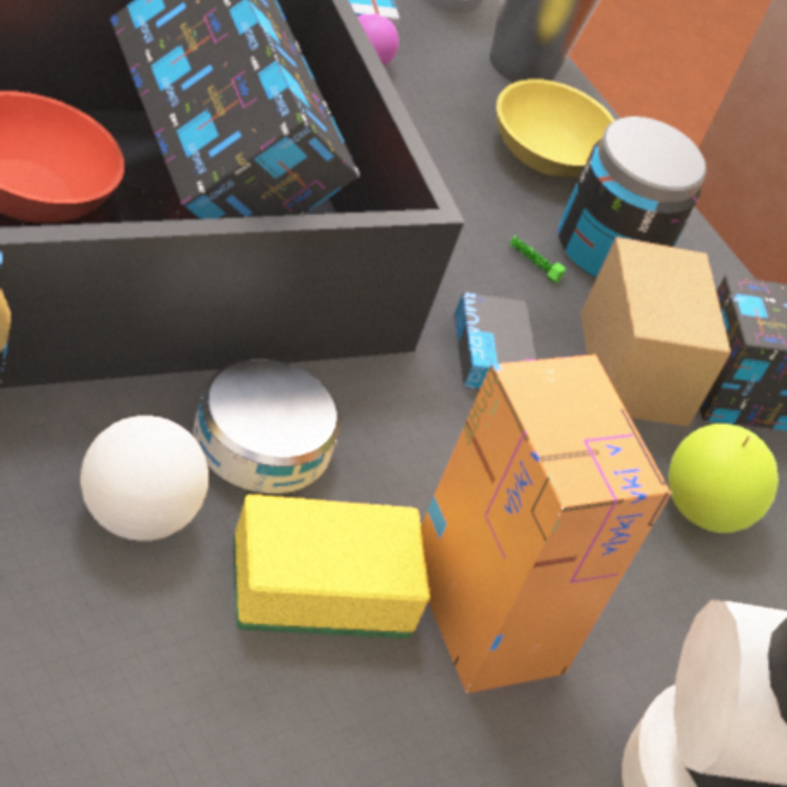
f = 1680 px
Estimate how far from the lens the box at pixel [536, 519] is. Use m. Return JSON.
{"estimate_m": 0.867}
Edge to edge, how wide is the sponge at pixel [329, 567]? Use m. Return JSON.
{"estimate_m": 0.074}
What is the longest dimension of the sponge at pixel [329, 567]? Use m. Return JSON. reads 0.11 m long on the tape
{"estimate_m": 0.11}
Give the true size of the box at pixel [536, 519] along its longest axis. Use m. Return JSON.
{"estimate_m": 0.205}
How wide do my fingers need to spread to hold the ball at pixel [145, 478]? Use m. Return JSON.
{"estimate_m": 0.069}
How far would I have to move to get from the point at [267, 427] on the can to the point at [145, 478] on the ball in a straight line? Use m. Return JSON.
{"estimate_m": 0.108}
